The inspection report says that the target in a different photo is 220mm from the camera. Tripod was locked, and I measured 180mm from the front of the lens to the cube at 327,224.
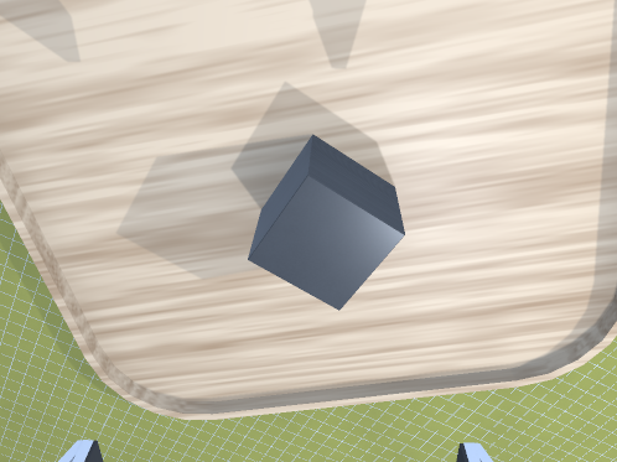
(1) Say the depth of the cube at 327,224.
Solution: 180mm.
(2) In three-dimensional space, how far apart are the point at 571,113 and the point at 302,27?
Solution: 102mm
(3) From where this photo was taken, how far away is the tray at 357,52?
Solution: The camera is 190mm from the tray at 357,52.
